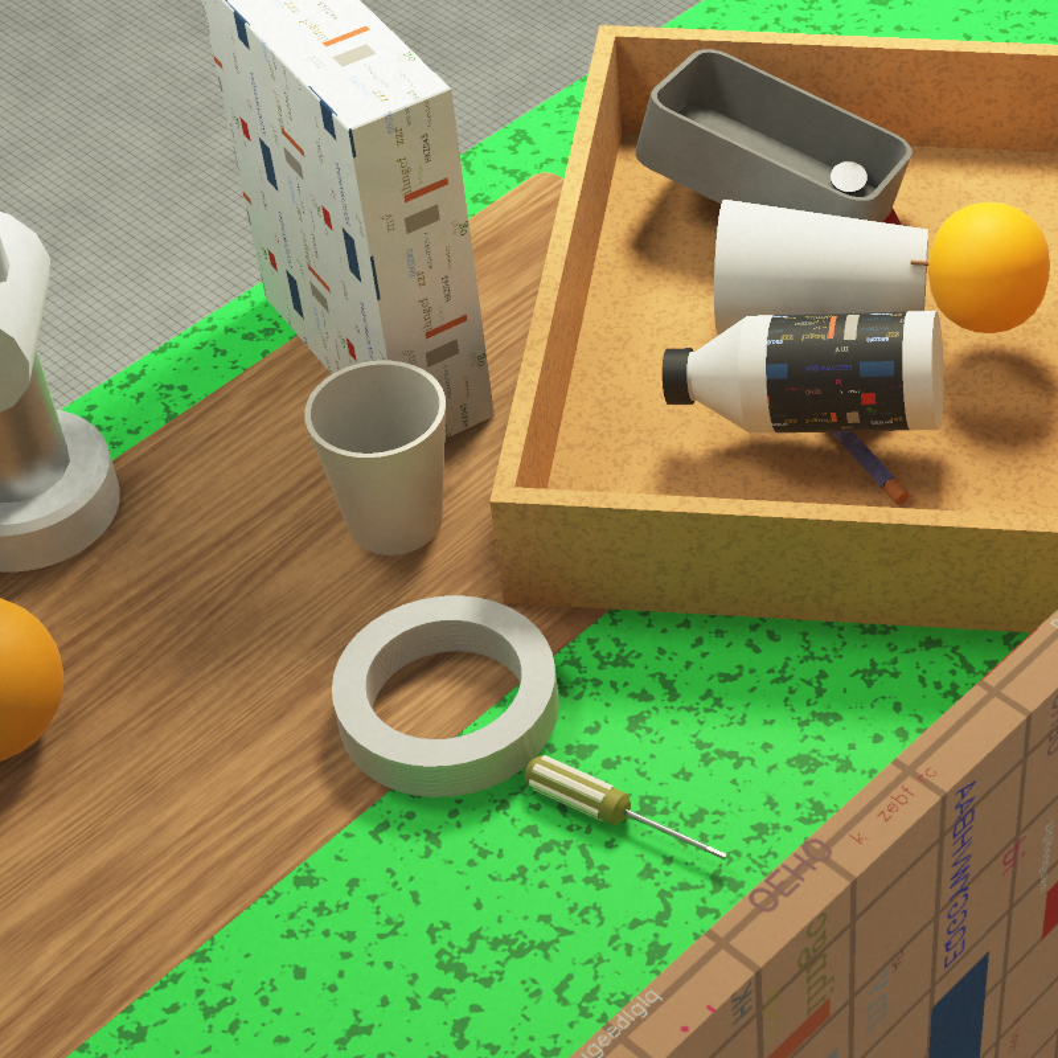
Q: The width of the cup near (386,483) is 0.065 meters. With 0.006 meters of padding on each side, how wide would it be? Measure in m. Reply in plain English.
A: It works out to 0.077 meters.
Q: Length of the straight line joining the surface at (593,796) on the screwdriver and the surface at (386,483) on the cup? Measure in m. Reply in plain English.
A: It comes to 0.212 meters.
